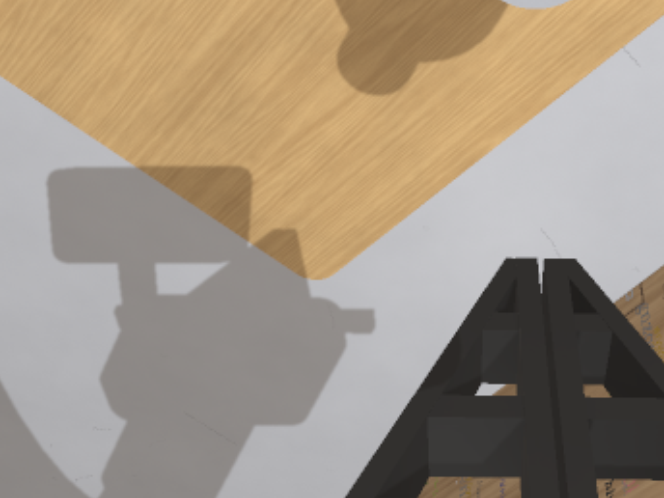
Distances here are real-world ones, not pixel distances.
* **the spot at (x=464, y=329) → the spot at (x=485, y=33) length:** 266 mm
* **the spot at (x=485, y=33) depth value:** 347 mm
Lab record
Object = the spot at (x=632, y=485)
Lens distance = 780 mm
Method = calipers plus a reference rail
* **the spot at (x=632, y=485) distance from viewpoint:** 780 mm
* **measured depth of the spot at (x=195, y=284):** 463 mm
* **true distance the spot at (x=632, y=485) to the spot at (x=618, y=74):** 556 mm
